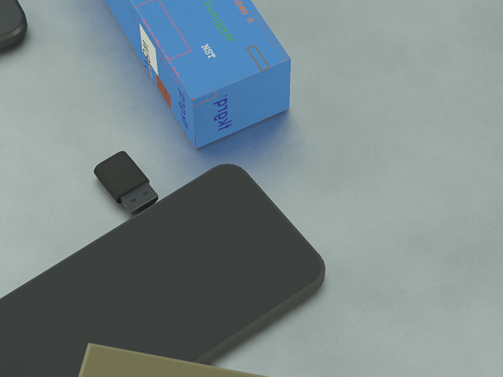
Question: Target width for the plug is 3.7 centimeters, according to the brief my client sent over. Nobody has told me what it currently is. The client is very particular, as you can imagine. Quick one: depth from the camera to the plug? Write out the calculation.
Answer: Actual size ≈ 1.6 cm
Edges: (111, 195), (141, 171)
Size in pixels = sqrt((141 - 111)^2 + (195 - 171)^2) = 38 px
Focal length ≈ 1450 px
Distance from the camera = focal length * actual size / size in pixels = 1450 * 1.6 / 38 = 61.1 cm
